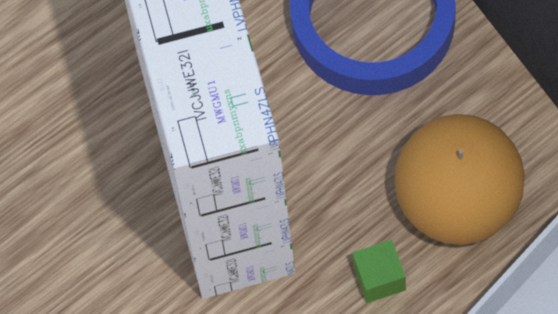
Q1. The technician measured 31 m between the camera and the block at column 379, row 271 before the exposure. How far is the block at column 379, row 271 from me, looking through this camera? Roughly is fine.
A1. 31 m can't be right. It looks like about 1.6 m.

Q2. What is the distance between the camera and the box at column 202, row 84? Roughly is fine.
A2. approximately 1.5 m

